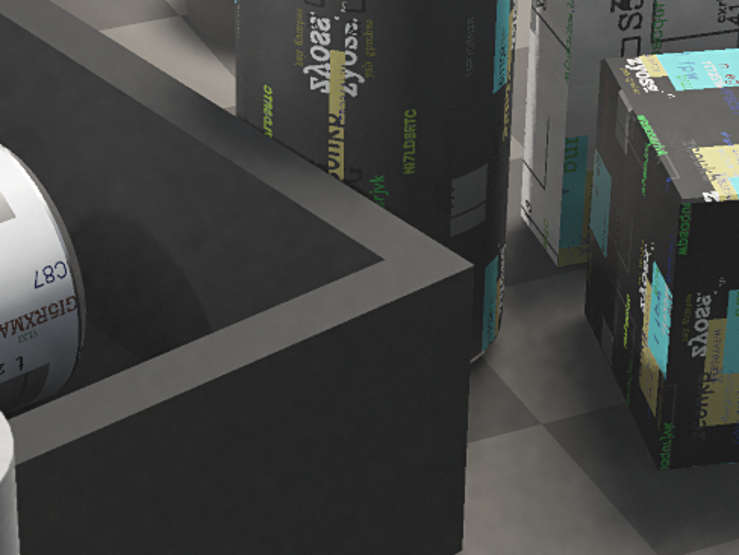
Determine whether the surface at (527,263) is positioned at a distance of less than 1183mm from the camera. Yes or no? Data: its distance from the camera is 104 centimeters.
Yes.

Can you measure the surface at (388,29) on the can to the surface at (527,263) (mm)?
169

